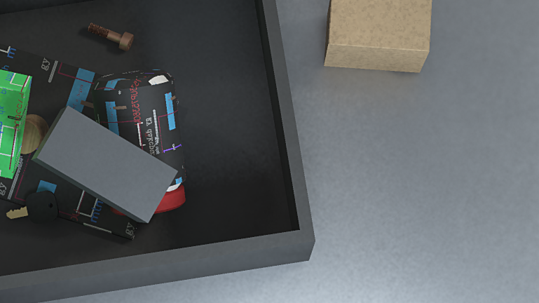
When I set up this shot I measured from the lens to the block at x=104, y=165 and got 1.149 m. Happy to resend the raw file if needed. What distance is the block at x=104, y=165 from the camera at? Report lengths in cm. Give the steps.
Distance from the camera = 114.9 cm (from the question)
Answer: 114.9 cm
